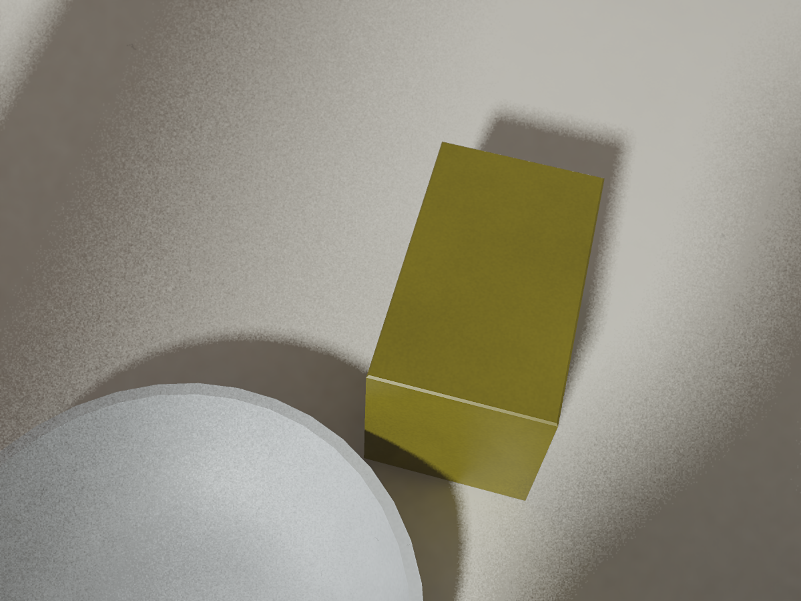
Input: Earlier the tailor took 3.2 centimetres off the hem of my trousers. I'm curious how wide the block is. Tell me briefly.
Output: Looks like 4.3 centimetres.
